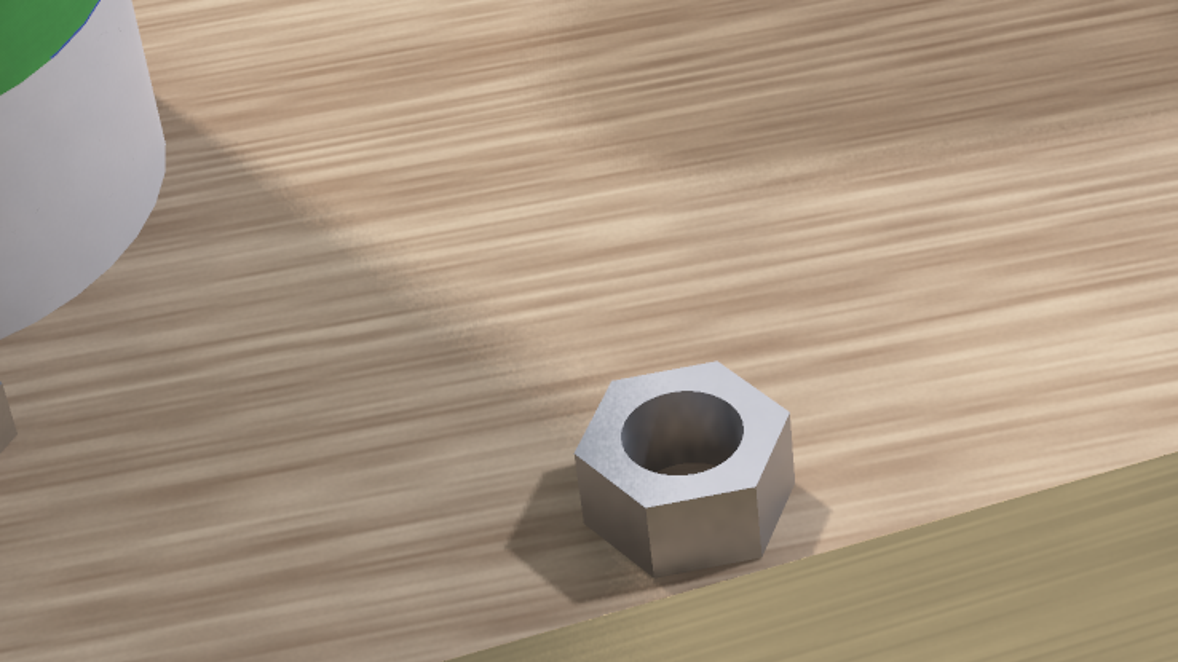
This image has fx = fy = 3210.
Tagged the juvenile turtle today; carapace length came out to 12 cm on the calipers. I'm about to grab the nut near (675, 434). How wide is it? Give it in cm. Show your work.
Depth ≈ 43.2 cm
Endpoints: (579, 489), (792, 449)
Apparent span = √((792 - 579)² + (489 - 449)²) = 217 px
Actual span = depth · apparent span / focal length = 43.2 · 217 / 3210 = 2.9 cm
